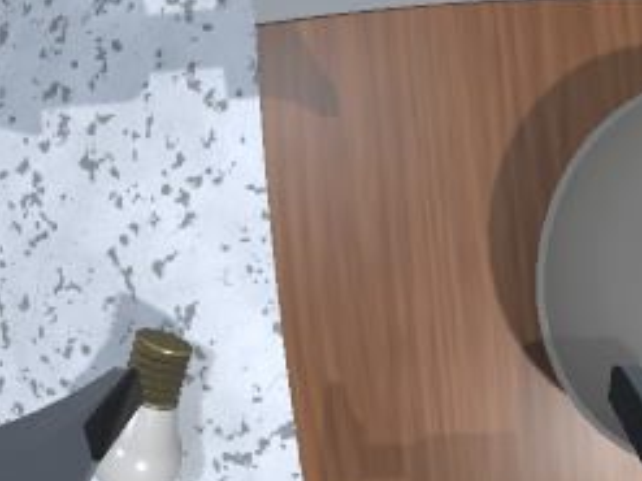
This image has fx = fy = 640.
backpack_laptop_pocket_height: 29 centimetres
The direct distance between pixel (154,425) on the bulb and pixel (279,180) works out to 11.4 centimetres.
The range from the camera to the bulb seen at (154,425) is 24.6 centimetres.
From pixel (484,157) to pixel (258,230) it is 10 centimetres.
